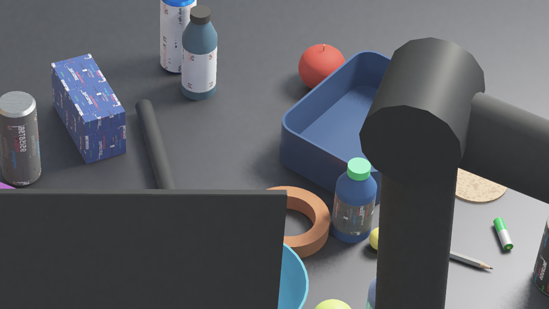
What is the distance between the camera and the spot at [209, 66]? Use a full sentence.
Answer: The distance from the camera to the spot at [209, 66] is 2.06 m.
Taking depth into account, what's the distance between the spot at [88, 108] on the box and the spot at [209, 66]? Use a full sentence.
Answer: The direct distance between the spot at [88, 108] on the box and the spot at [209, 66] works out to 0.21 m.
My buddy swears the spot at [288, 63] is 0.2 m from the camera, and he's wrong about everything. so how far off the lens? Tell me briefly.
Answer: The depth of the spot at [288, 63] is 2.18 m.
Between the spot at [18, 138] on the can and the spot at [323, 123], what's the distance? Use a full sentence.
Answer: The segment joining the spot at [18, 138] on the can and the spot at [323, 123] has a length of 0.46 m.
